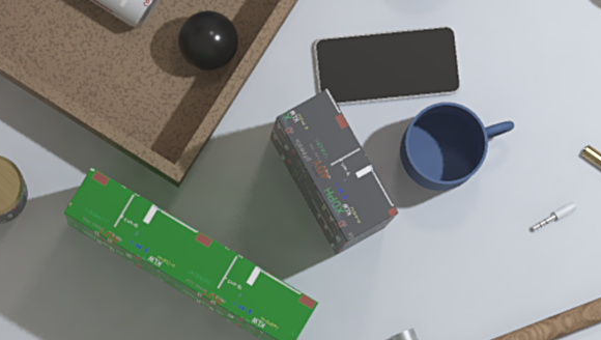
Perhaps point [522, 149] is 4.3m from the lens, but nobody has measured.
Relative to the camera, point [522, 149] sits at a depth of 3.71m.
